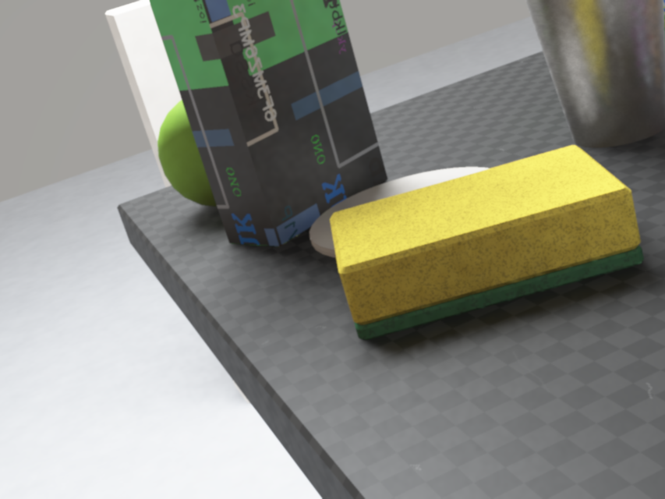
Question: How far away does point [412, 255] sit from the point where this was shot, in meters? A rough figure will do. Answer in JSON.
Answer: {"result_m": 0.37}

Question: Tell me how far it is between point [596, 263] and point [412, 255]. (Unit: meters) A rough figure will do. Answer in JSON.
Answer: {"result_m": 0.07}

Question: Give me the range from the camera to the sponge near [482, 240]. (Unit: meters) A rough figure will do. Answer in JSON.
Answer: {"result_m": 0.37}

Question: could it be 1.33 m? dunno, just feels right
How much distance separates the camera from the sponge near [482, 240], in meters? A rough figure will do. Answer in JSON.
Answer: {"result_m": 0.37}

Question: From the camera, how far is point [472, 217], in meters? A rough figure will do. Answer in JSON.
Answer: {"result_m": 0.39}

